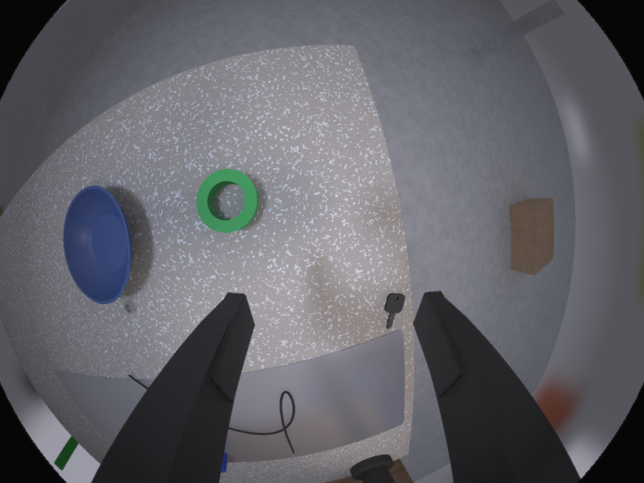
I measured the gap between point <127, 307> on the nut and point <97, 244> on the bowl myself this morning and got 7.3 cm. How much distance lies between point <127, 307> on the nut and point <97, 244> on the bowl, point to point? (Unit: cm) 7.3 cm
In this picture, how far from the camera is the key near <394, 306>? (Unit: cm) 20.7 cm
